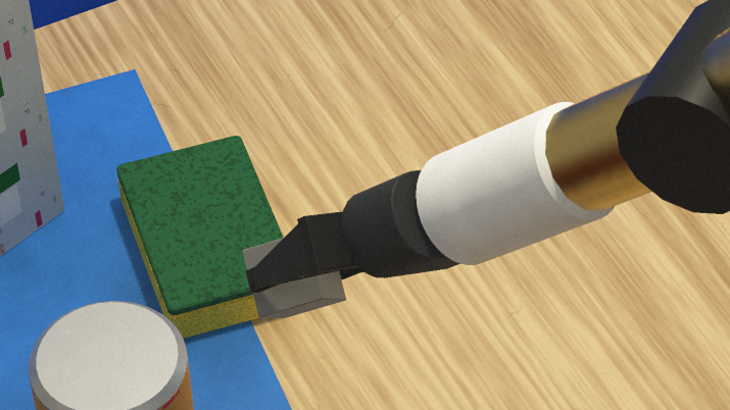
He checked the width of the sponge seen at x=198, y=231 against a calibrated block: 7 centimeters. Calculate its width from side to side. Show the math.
Actual span = 7.0 cm (as stated)
So the width is 7.0 cm.
